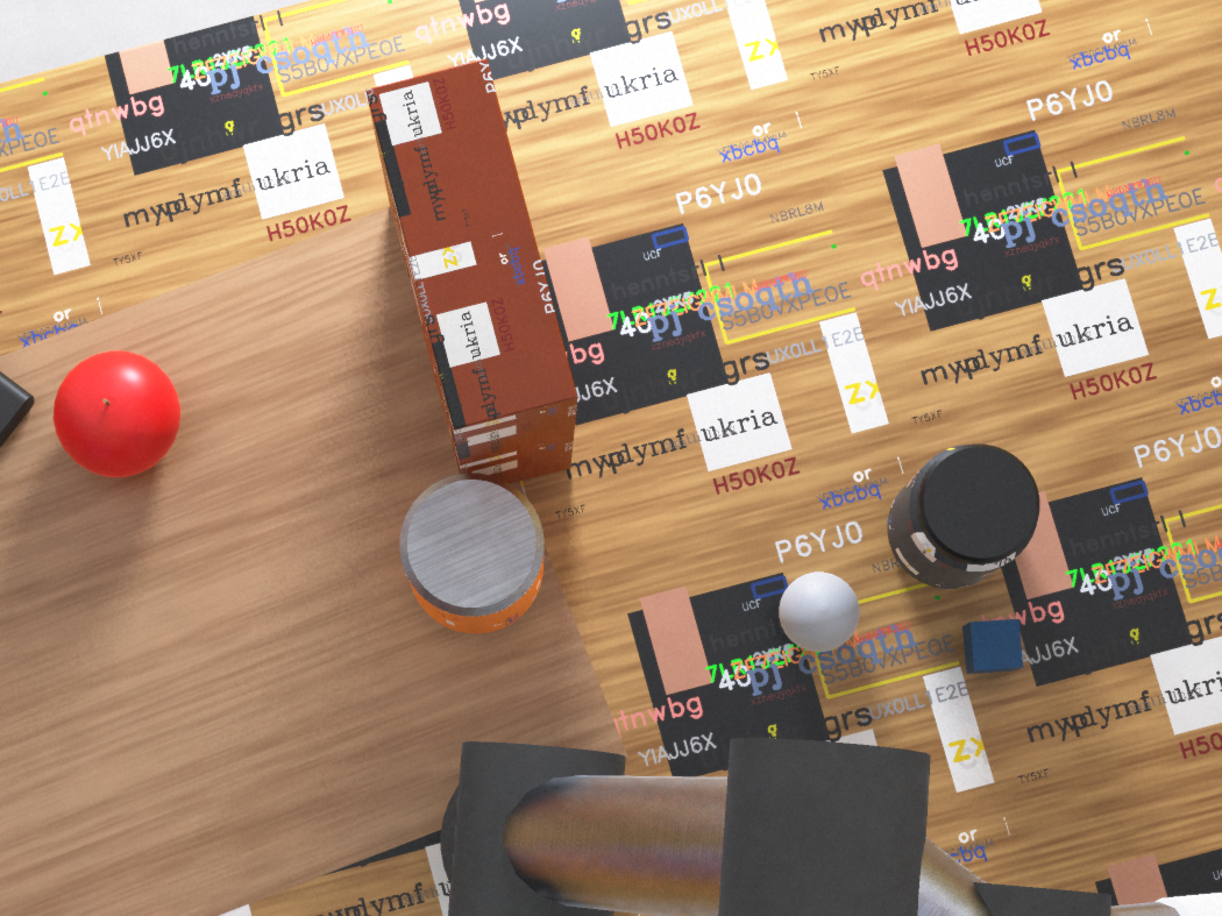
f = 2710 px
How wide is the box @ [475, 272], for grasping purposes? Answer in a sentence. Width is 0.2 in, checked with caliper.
0.2 in can't be right. It looks like about 0.2 feet.
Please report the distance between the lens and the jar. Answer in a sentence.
Its depth is about 4.5 feet.
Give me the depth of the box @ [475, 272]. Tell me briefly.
Somewhere near 4.2 feet.
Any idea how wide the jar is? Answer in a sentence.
My estimate is 0.2 feet.
